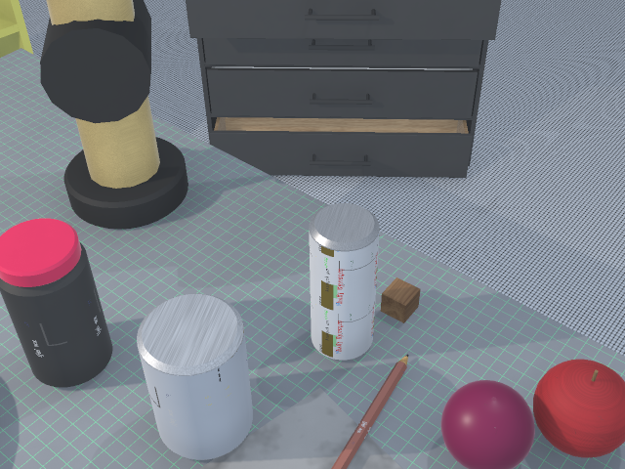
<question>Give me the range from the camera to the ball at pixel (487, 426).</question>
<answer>About 542 millimeters.</answer>
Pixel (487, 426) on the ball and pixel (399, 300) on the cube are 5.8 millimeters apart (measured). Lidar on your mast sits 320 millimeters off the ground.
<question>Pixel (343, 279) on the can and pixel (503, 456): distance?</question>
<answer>About 168 millimeters.</answer>
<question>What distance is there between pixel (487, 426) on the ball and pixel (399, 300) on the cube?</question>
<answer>That 5.8 millimeters doesn't fit this picture. I'd estimate 163 millimeters.</answer>
